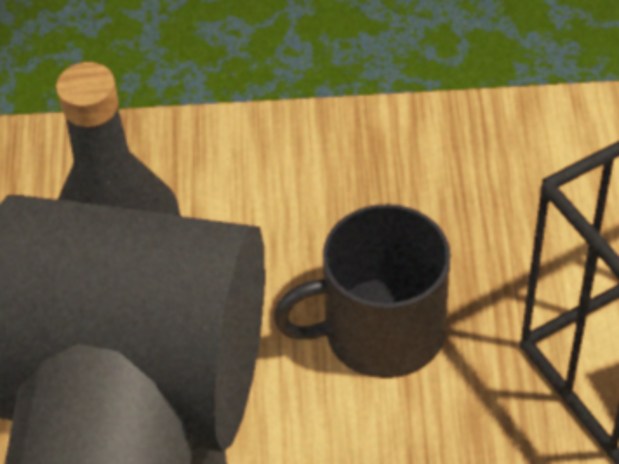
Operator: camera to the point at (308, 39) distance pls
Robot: 244.6 centimetres.
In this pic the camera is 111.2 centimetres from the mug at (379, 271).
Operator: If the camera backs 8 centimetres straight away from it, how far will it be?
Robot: 119.2 centimetres.
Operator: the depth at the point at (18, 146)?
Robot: 121.1 centimetres.
